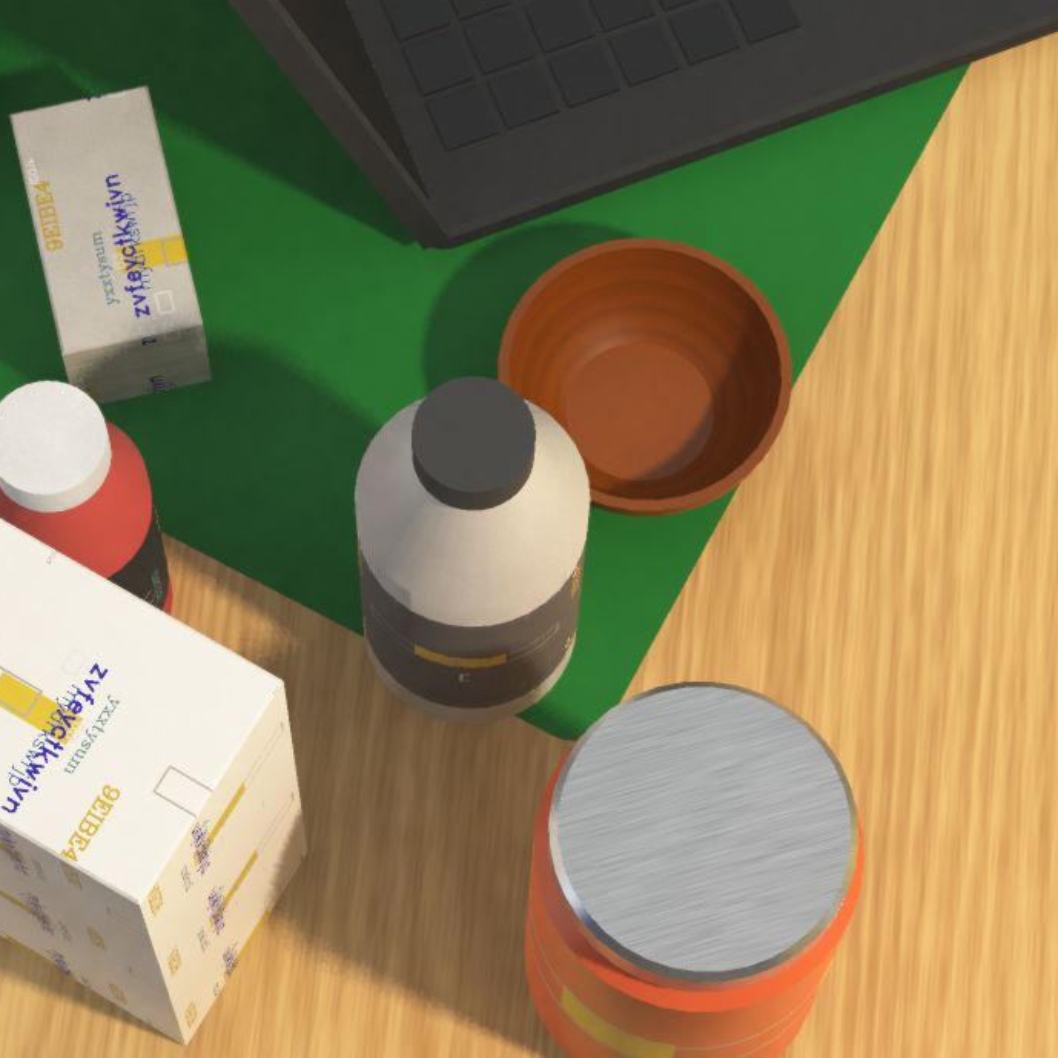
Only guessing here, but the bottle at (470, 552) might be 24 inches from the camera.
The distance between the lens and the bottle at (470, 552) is 35.2 inches.
